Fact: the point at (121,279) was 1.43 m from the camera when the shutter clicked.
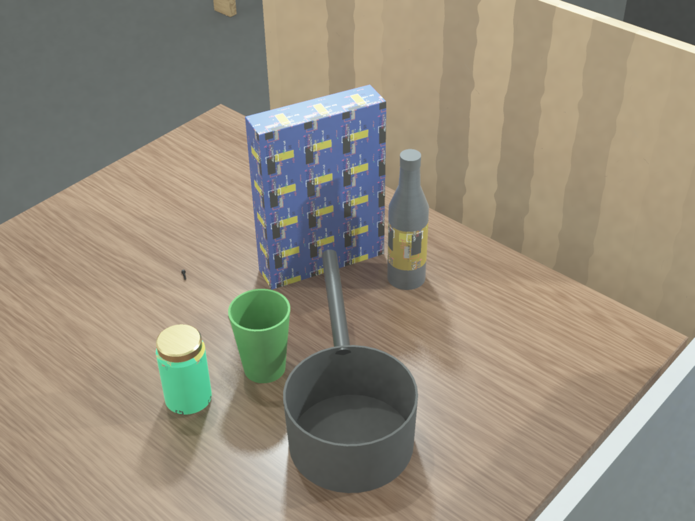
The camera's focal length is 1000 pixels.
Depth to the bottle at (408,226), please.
1.33 m.

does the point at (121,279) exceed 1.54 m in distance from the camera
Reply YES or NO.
NO.

